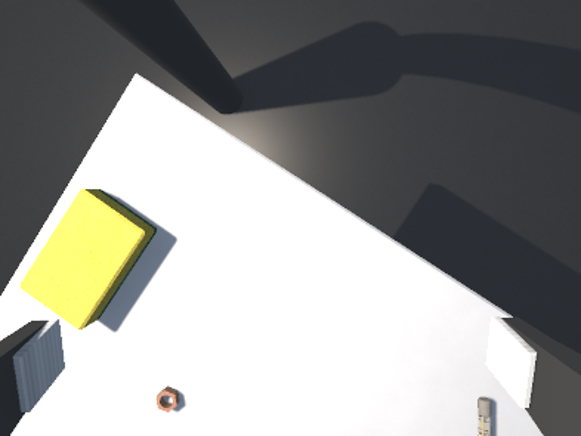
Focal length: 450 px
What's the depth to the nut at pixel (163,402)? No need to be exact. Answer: Approximately 37 centimetres.
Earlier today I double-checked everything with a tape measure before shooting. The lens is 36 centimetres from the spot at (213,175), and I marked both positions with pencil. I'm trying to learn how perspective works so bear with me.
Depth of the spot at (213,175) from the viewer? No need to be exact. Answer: 36 centimetres from the camera.
